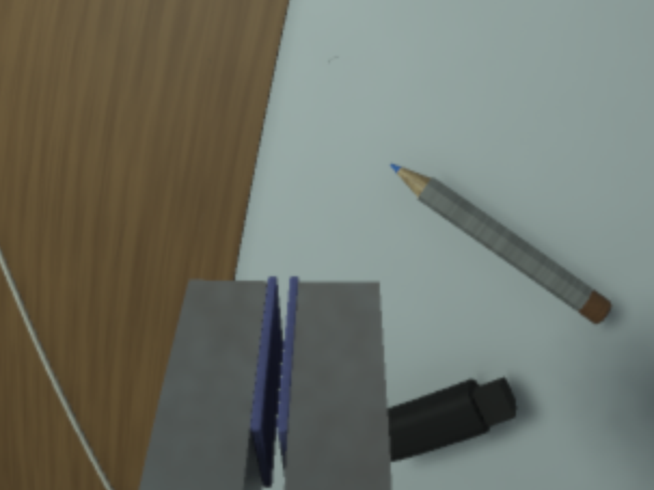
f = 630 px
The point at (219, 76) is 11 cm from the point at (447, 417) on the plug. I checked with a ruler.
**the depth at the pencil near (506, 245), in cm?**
The camera is 14.7 cm from the pencil near (506, 245).

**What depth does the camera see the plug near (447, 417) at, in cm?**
It's 15.6 cm away.

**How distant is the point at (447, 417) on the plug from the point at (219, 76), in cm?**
The stated value is 11 cm.

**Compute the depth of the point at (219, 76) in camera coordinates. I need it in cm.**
That's 16.9 cm.

